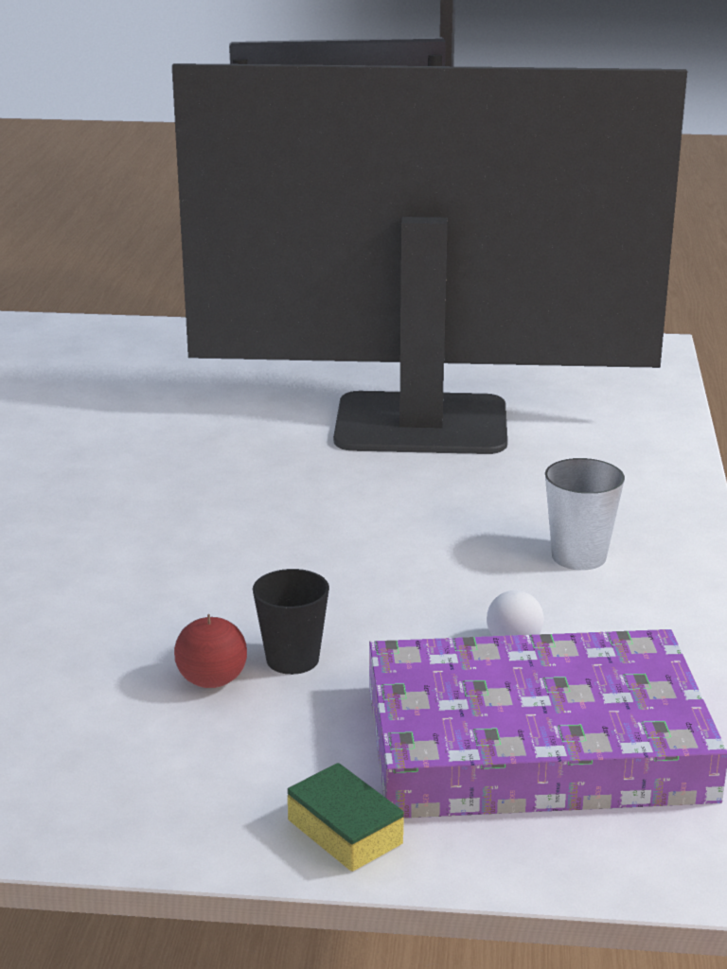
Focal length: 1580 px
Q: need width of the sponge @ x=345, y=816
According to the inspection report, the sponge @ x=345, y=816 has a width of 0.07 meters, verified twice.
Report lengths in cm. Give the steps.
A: Actual span = 7.0 cm (your figure)
No estimate is needed, so the answer is 7.0 cm.
